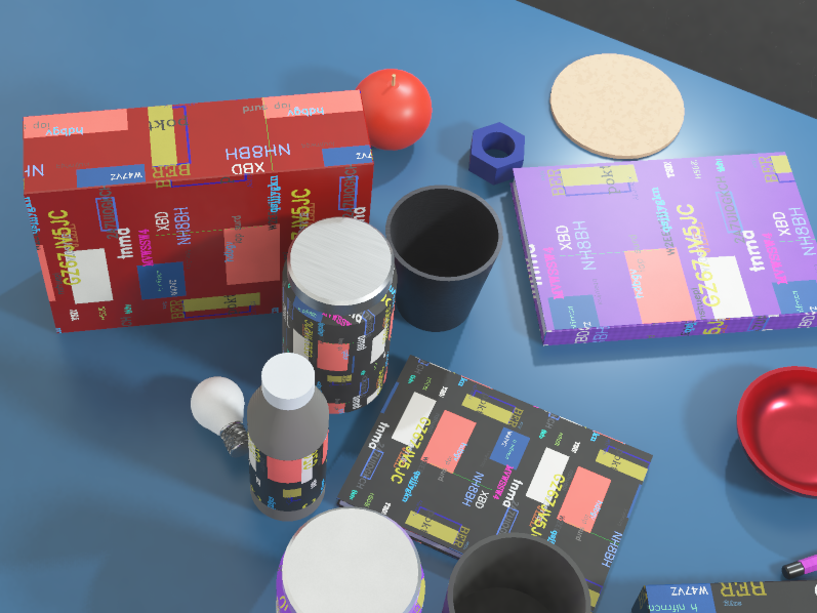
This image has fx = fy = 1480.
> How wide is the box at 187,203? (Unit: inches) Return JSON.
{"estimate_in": 8.3}
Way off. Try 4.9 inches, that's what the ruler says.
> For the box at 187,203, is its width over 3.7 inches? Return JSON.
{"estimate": true}
